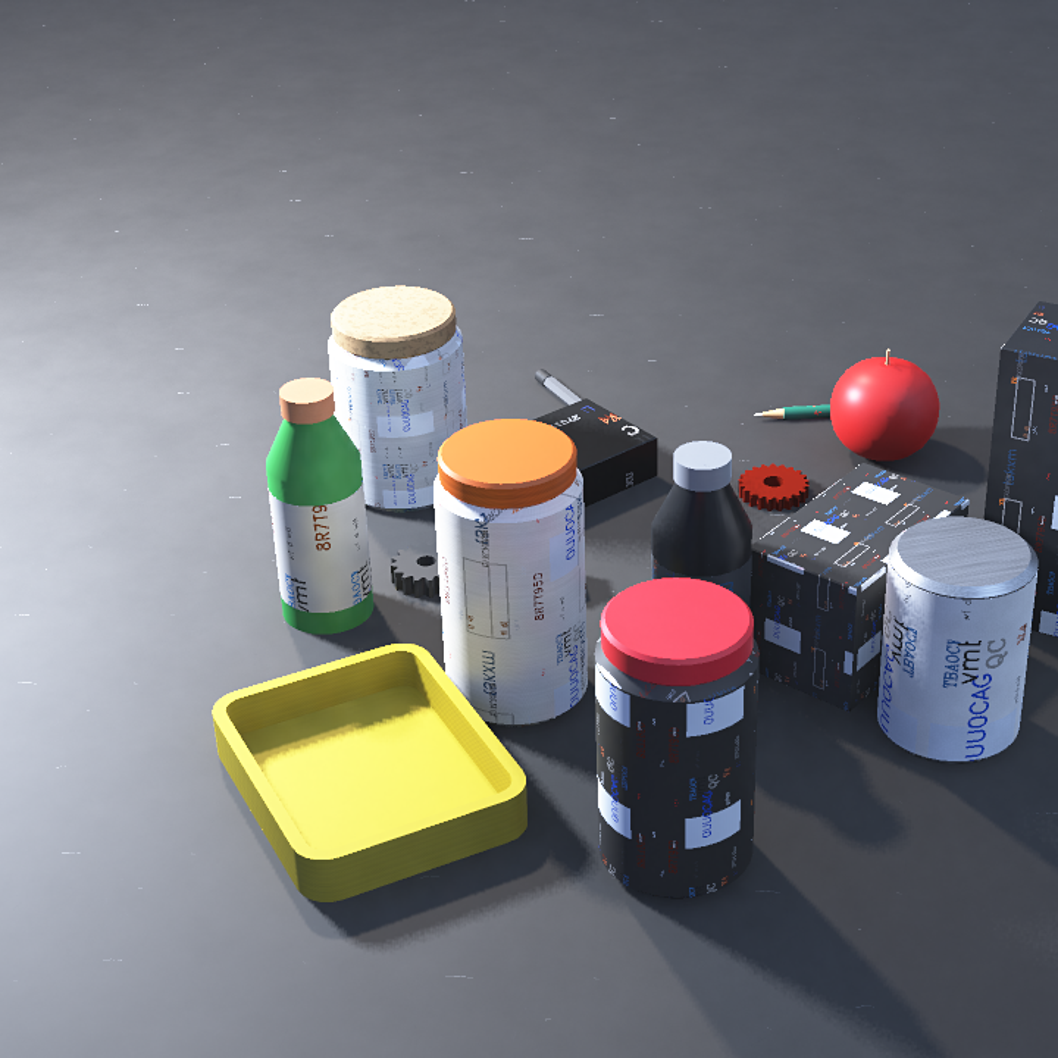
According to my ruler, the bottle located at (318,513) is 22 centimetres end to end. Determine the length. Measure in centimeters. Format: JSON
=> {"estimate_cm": 22}
